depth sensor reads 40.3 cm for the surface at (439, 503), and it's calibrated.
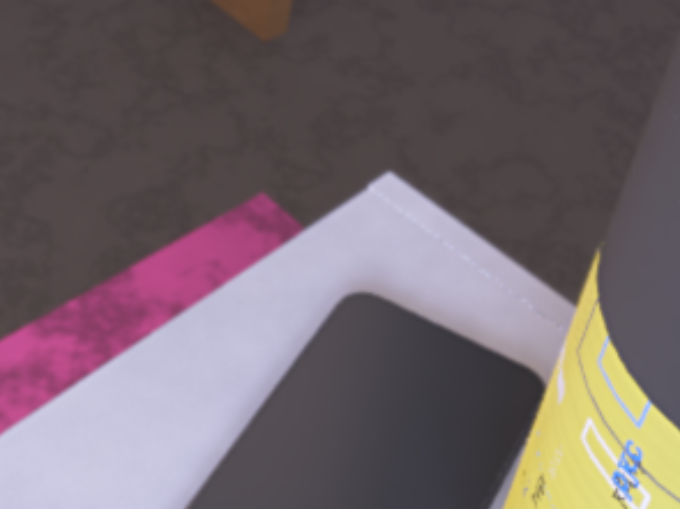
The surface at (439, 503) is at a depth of 40.3 cm.
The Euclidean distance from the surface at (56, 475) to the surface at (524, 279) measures 16.2 cm.
